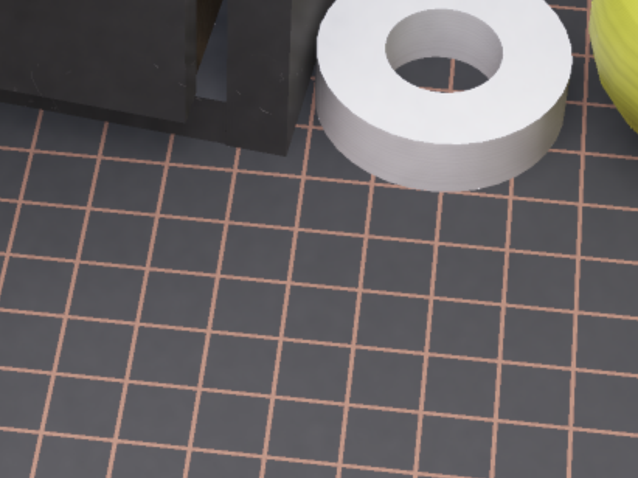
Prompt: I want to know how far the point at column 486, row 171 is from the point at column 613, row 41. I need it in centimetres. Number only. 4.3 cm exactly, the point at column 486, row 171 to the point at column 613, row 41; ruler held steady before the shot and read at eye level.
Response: 4.3

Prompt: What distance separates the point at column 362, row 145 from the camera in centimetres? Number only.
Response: 60.3

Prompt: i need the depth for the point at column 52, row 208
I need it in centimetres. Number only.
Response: 59.8

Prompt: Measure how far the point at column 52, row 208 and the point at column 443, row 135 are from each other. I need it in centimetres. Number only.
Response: 9

